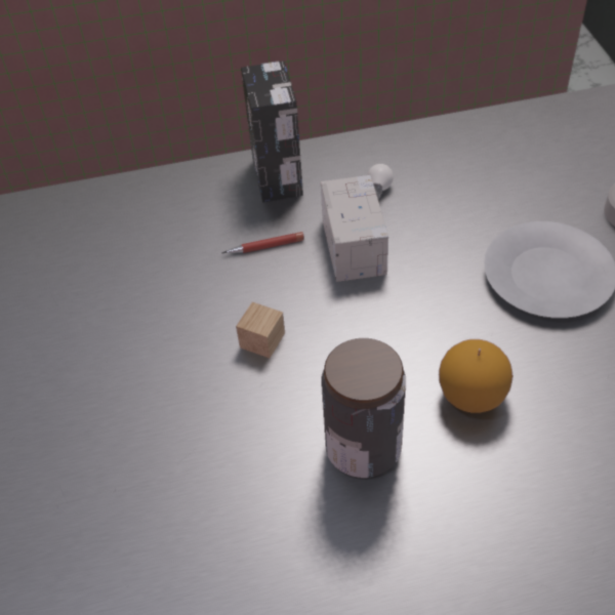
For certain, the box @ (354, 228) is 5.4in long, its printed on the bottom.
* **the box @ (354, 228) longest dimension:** 5.4in.
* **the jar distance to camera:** 32.7in.
